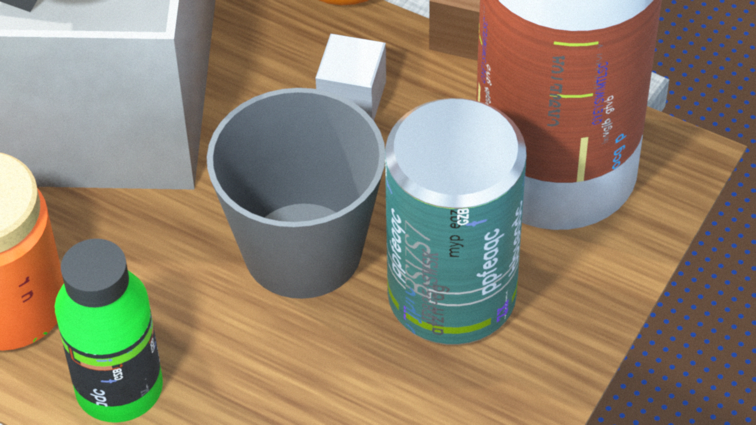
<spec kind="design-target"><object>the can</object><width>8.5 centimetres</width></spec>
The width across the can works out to 6.5 centimetres.
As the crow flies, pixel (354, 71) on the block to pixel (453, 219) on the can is 18 centimetres.
